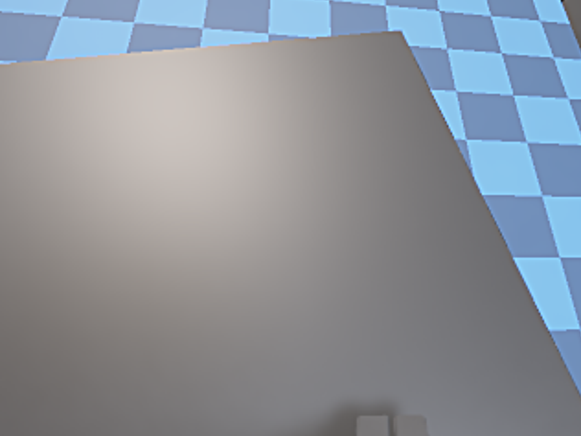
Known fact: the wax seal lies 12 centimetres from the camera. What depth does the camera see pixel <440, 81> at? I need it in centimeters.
27.7 centimetres.
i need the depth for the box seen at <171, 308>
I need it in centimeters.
Approximately 15.7 centimetres.
